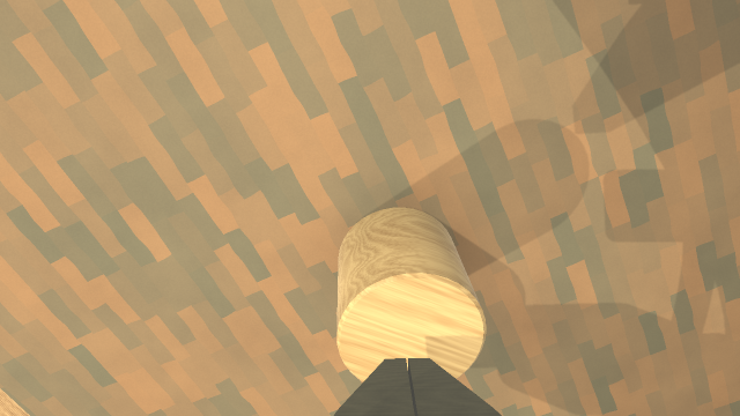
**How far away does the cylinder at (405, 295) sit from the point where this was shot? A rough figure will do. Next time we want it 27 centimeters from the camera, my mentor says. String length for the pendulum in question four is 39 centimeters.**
Approx. 19 centimeters.

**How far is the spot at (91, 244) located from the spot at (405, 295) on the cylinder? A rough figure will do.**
Approx. 16 centimeters.

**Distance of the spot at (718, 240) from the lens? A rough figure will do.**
Approx. 26 centimeters.

